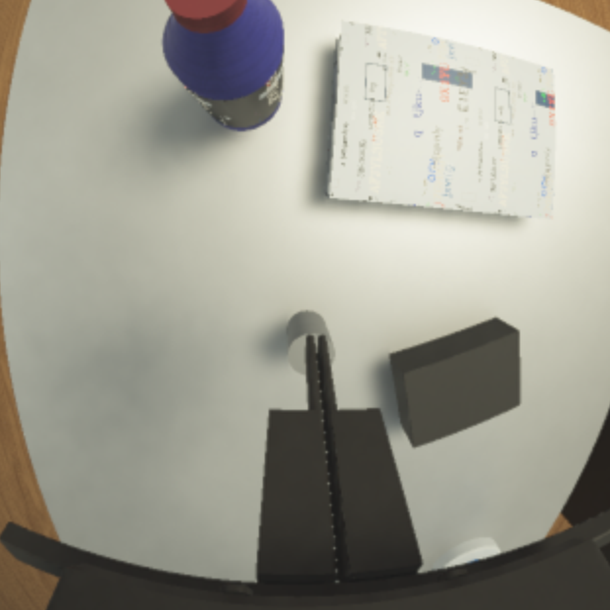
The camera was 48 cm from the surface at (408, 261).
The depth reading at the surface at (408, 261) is 48 cm.
